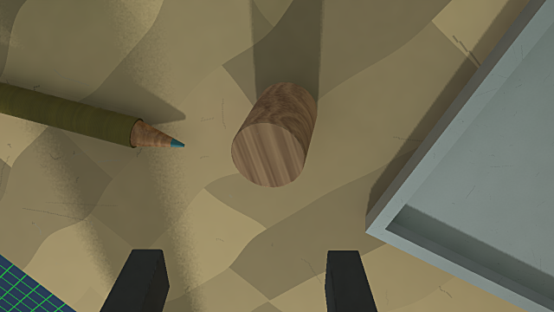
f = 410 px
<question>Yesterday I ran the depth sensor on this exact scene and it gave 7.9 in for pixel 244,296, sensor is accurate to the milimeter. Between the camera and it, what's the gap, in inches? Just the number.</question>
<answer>7.9</answer>
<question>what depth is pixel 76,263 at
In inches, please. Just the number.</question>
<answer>8.4</answer>
